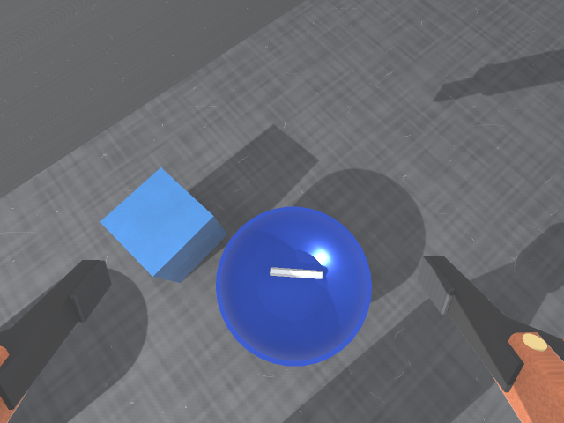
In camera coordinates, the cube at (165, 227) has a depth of 0.192 m.
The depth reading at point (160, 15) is 0.449 m.
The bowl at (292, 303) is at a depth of 0.223 m.
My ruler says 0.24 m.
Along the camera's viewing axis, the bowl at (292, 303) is 0.24 m out.
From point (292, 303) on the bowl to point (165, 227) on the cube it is 0.113 m.
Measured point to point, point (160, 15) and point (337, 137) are 0.396 m apart.
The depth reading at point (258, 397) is 0.224 m.
